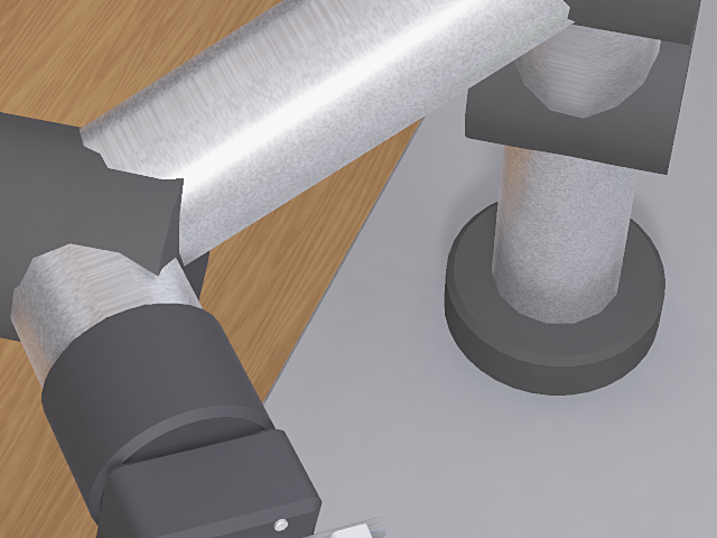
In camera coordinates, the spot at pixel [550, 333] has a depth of 116.6 cm.
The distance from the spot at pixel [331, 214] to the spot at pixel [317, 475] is 117.5 cm.
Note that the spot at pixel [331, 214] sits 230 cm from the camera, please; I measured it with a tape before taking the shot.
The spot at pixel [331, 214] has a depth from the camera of 230 cm.
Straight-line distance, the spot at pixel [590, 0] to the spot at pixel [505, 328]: 34.6 cm.
